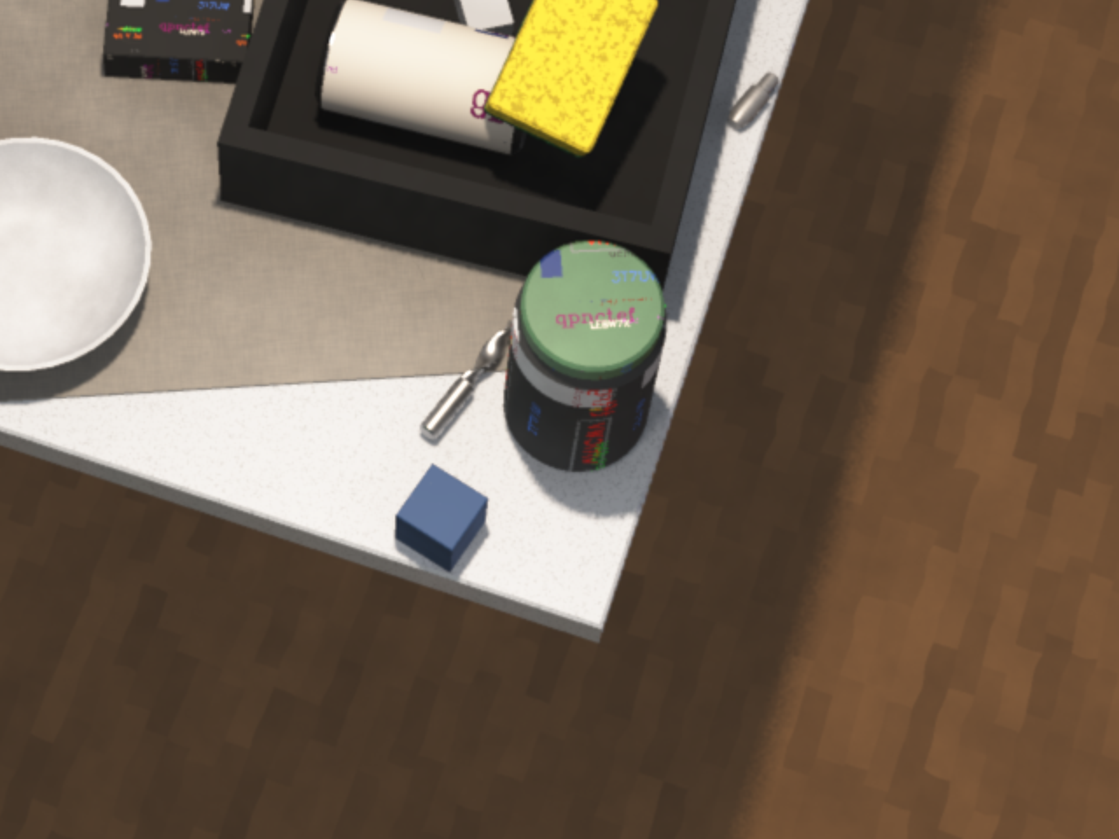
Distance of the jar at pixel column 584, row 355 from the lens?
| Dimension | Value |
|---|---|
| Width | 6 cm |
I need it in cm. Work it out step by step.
Actual size ≈ 6.0 cm (as stated)
Opposite edges: (510, 344), (658, 368)
Size in the image = √((658 − 510)² + (368 − 344)²) = 150 px
Focal length ≈ 3380 px
Depth = focal length × actual size ÷ size in the image = 3380 × 6.0 ÷ 150 = 135.2 cm
